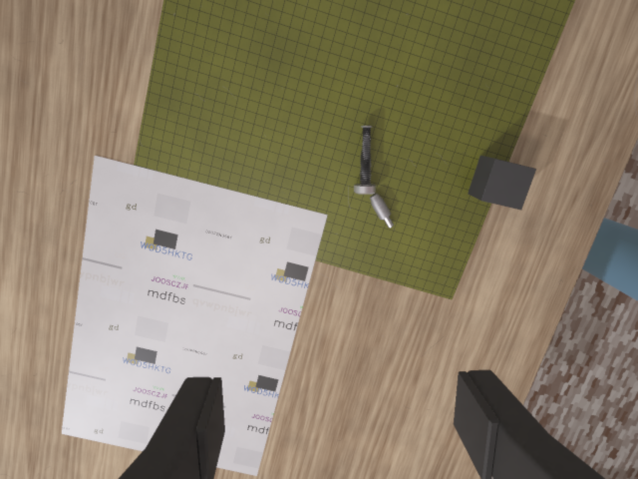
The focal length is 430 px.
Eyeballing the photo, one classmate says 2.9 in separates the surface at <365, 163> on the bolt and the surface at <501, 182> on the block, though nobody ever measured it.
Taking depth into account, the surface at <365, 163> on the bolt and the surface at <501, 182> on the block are 4.3 in apart.
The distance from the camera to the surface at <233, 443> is 18 in.
